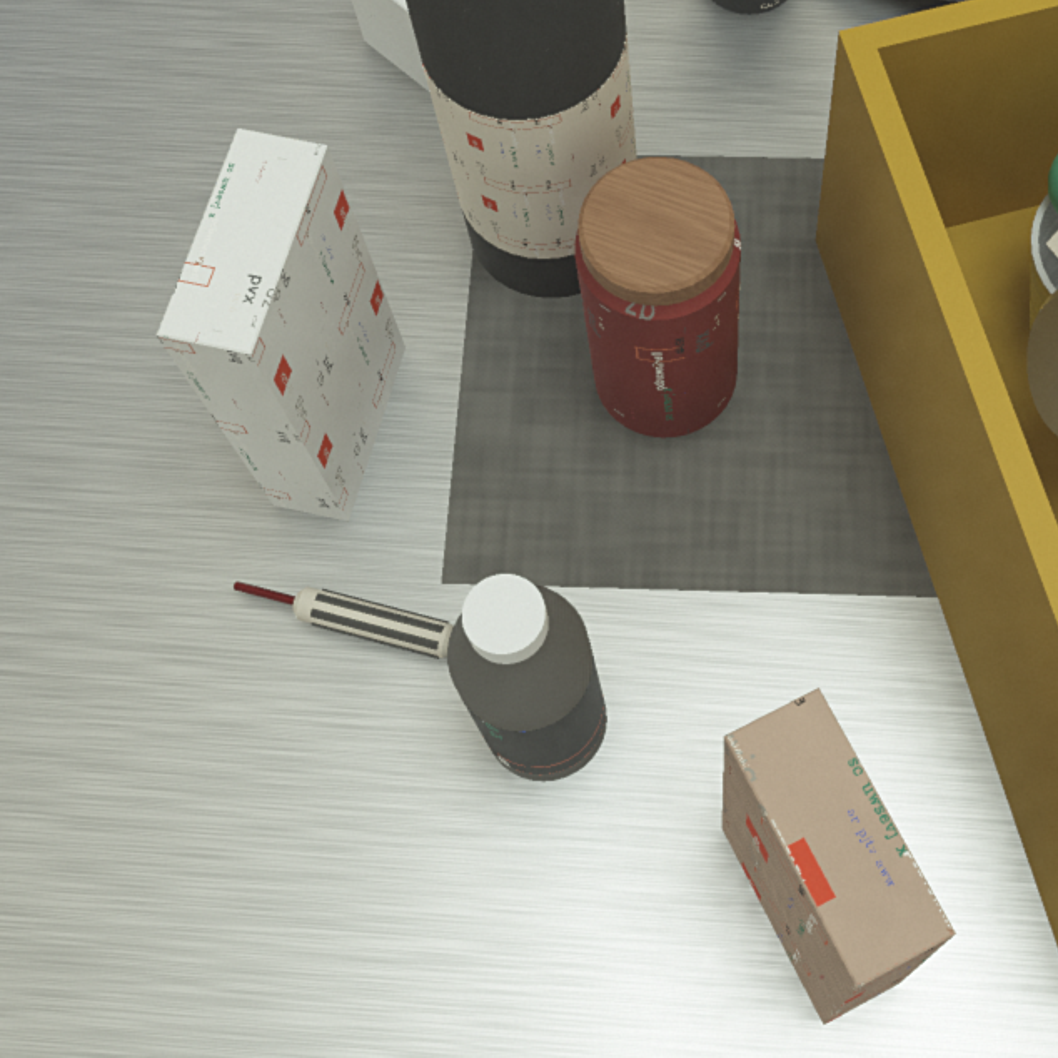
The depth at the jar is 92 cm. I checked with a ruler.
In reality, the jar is 9 cm wide.
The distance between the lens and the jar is 92 cm.
